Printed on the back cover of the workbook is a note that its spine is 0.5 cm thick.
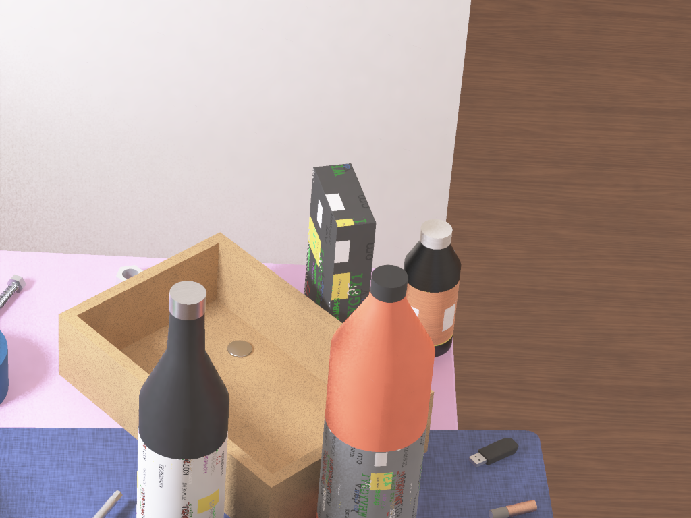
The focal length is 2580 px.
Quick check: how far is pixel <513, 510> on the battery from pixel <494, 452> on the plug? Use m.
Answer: 0.08 m
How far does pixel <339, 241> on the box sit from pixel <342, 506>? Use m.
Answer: 0.29 m
